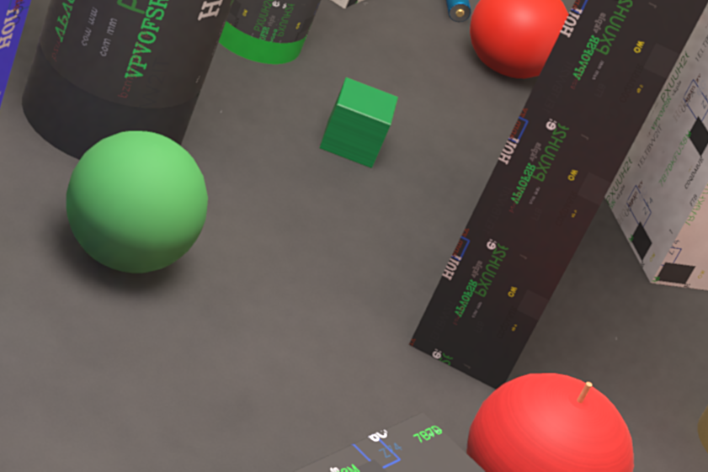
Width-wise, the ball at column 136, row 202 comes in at 6cm.
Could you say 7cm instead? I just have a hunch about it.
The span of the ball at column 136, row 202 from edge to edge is 6cm.
